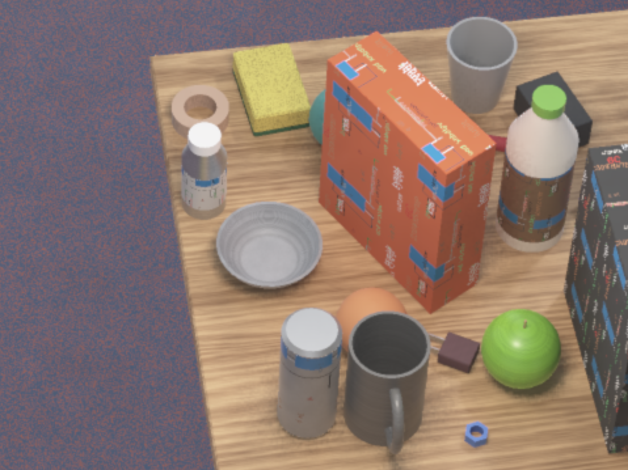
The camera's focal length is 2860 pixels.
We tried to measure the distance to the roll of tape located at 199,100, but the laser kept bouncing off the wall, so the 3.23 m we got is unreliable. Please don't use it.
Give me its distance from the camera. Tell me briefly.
That's 2.79 m.
